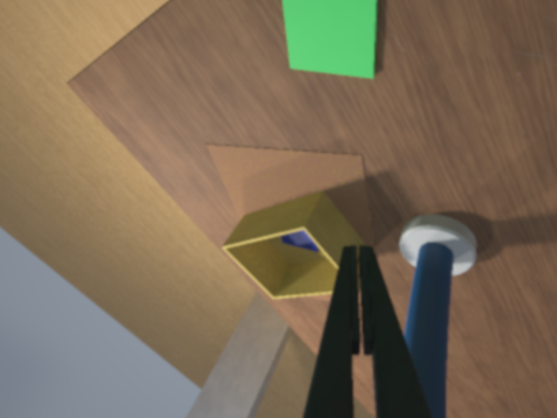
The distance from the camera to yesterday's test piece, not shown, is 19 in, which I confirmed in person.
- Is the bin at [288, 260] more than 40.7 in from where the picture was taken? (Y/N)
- N
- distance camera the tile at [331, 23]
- about 12.1 in
